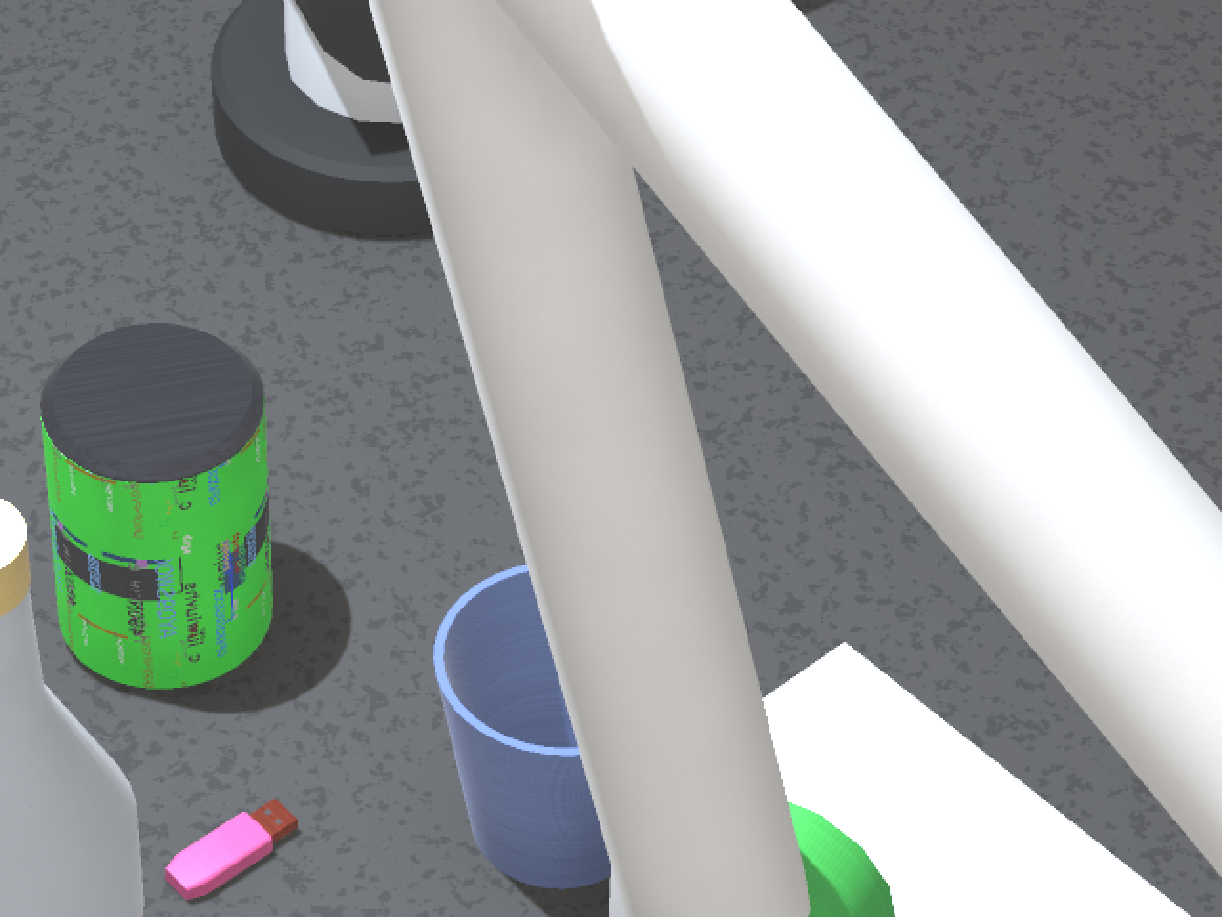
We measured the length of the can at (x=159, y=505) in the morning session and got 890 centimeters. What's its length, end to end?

About 13 centimeters, going by the photo. Is 890 centimeters a typo?

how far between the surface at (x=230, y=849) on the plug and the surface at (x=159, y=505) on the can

11 centimeters

